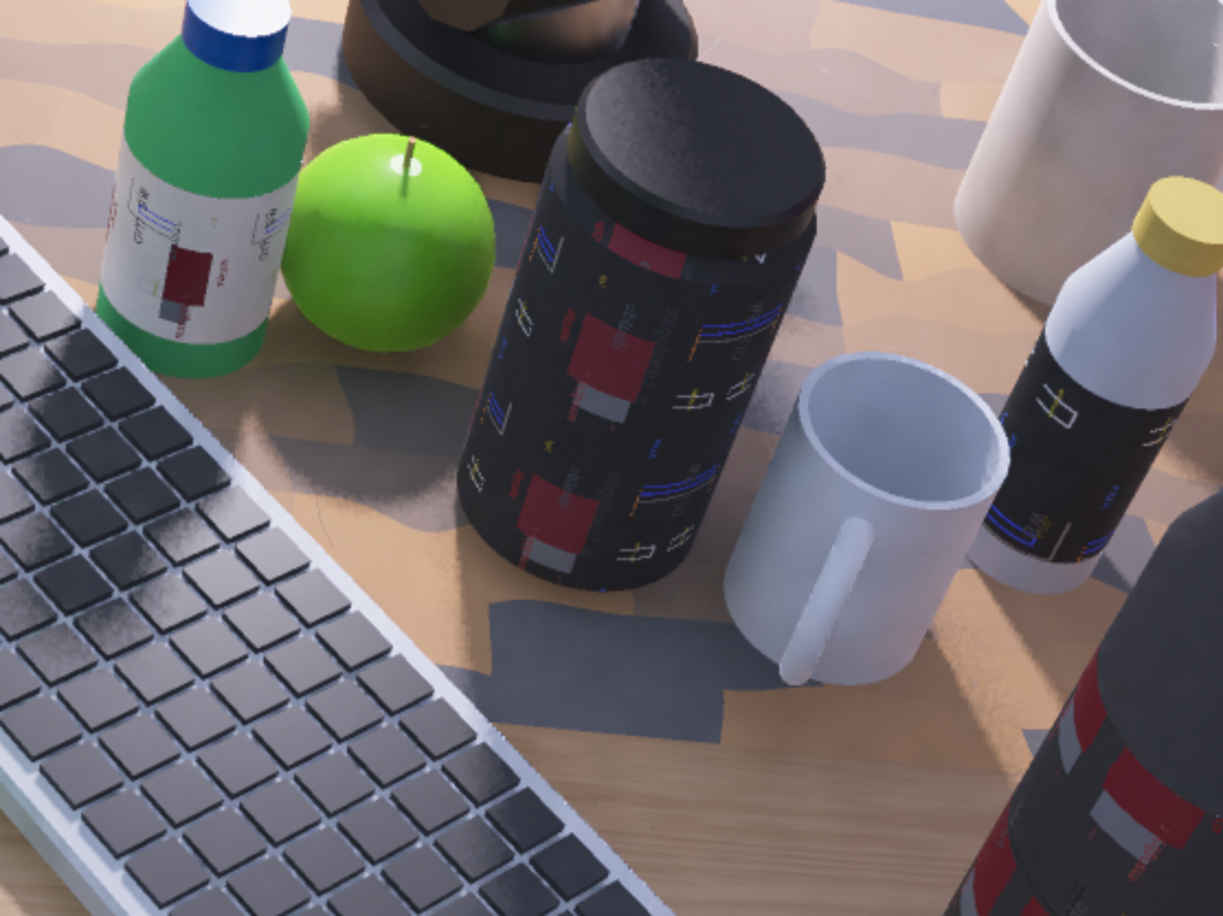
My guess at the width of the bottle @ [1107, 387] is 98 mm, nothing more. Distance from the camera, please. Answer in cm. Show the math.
Real size ≈ 4.9 cm
Edge pixels: (1033, 347), (1176, 419)
Apparent size = √((1176 − 1033)² + (419 − 347)²) = 160 px
Focal length ≈ 2730 px
Depth = focal length × real size / apparent size = 2730 × 4.9 / 160 = 83.6 cm
